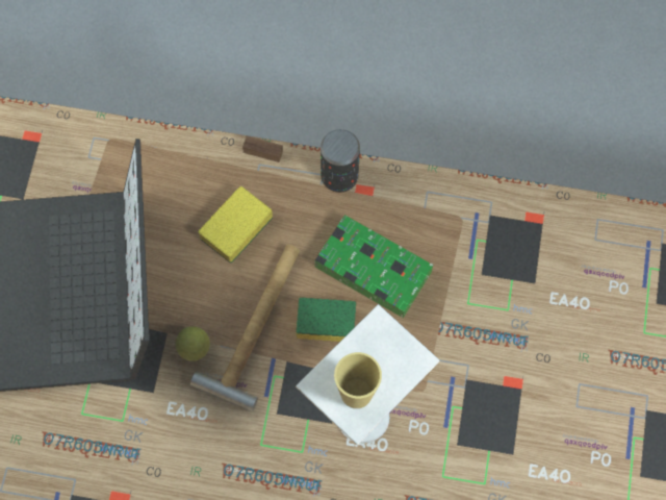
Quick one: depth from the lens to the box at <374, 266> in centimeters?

223 centimetres

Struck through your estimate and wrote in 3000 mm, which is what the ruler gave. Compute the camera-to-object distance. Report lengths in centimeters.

300 centimetres

